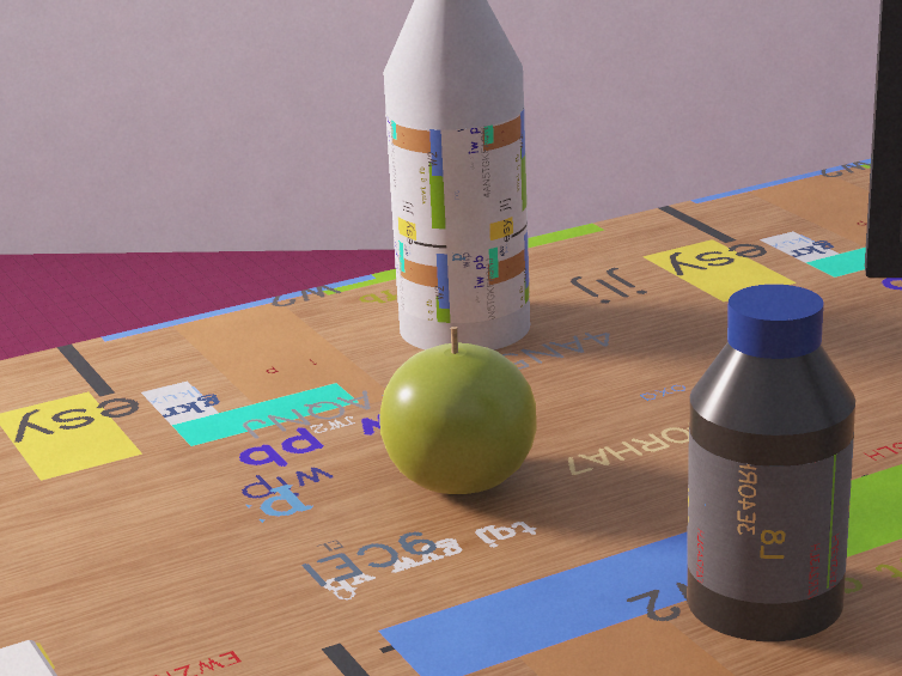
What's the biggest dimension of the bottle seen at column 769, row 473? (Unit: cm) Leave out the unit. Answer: 11.8
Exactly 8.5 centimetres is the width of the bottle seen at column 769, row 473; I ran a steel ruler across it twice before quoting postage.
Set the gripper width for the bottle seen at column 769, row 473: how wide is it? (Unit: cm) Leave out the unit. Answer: 8.5
